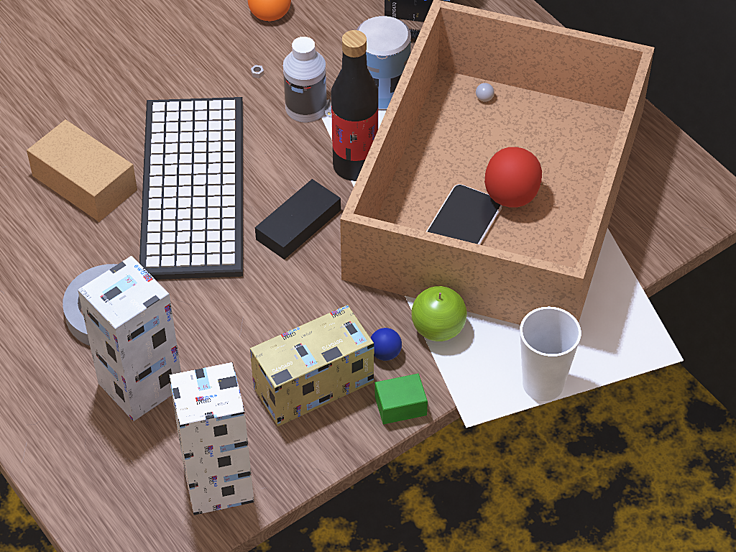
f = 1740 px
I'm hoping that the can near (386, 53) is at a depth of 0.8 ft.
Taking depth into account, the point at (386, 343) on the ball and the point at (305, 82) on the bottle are 1.3 ft apart.
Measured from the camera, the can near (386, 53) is 7.5 ft away.
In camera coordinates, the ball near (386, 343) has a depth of 6.9 ft.
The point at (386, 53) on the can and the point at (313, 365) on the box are 1.6 ft apart.
